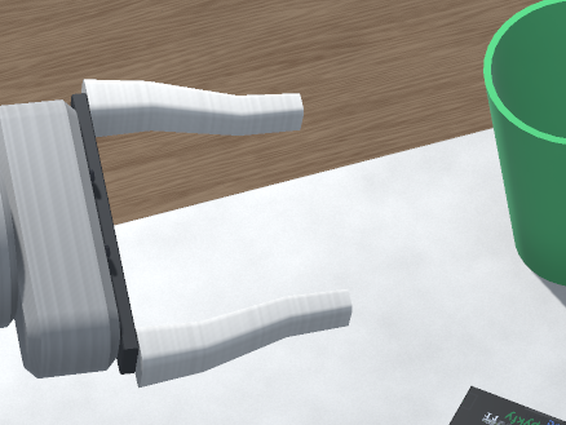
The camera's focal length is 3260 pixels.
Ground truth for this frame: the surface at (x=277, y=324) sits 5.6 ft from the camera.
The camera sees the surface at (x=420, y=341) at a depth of 6.2 ft.
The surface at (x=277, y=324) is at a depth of 5.6 ft.
